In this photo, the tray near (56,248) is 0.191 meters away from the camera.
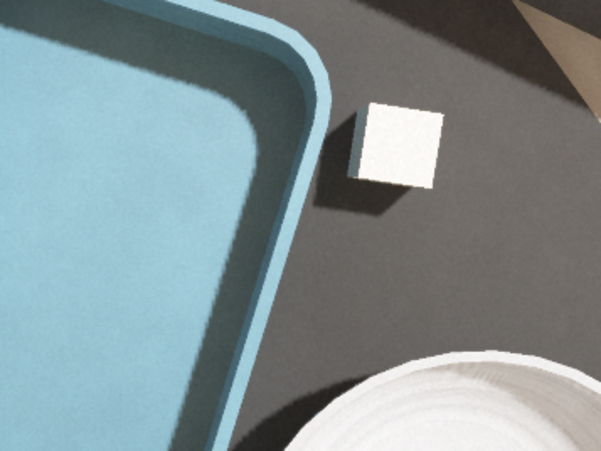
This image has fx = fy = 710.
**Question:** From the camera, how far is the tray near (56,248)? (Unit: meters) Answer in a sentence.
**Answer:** The tray near (56,248) sits 0.191 meters from the camera.

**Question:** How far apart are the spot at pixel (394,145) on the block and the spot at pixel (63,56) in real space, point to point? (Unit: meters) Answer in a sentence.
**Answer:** The spot at pixel (394,145) on the block and the spot at pixel (63,56) are 0.091 meters apart.

